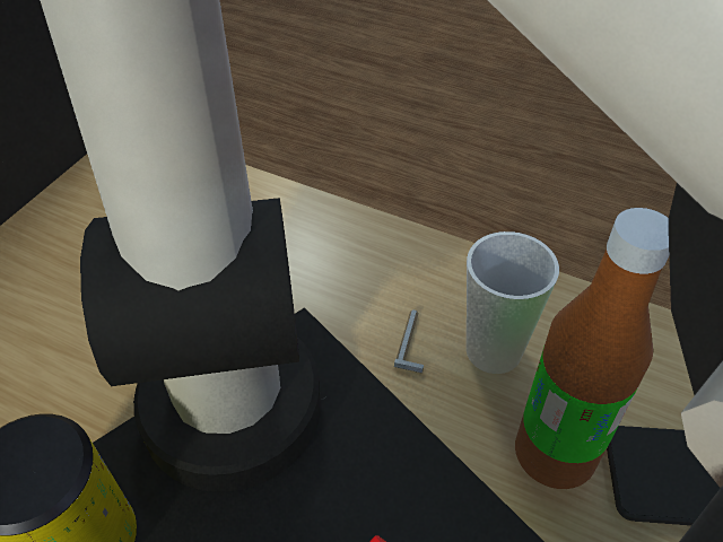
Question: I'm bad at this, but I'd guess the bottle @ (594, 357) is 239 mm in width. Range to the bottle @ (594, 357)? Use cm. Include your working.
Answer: True size ≈ 5.8 cm
Endpoints: (552, 324), (646, 371)
Size in the image = √((646 - 552)² + (371 - 324)²) = 105 px
Focal length ≈ 710 px
Depth = focal length · true size / size in the image = 710 · 5.8 / 105 = 39.2 cm
